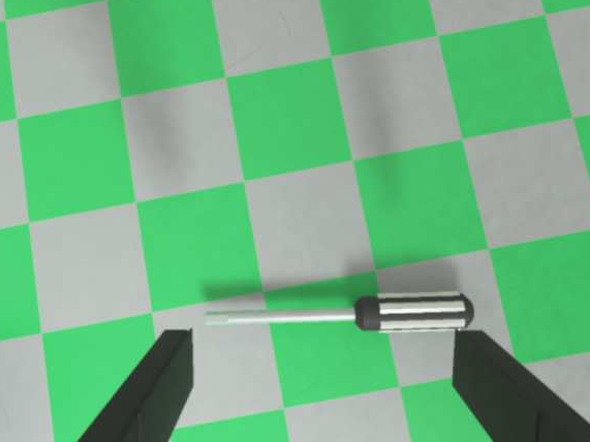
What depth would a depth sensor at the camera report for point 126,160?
19.6 centimeters
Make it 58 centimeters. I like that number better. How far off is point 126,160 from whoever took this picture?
19.6 centimeters
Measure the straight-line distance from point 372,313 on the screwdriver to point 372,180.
6 centimeters
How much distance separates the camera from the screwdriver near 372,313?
16.8 centimeters
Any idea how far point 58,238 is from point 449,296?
17.6 centimeters
